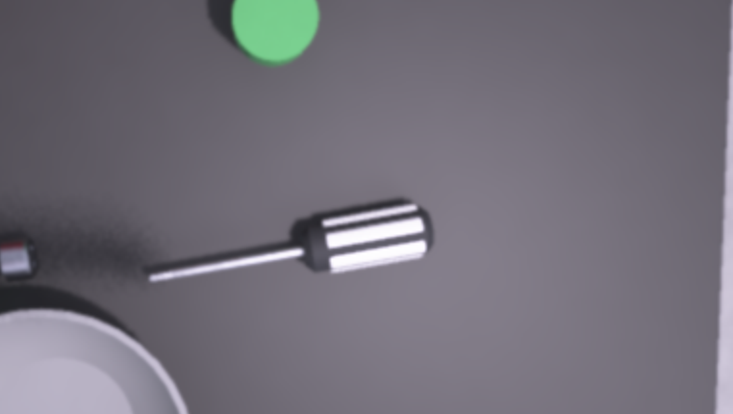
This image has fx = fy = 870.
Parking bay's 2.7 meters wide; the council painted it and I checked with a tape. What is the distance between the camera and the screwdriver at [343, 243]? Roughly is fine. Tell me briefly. 0.36 meters.
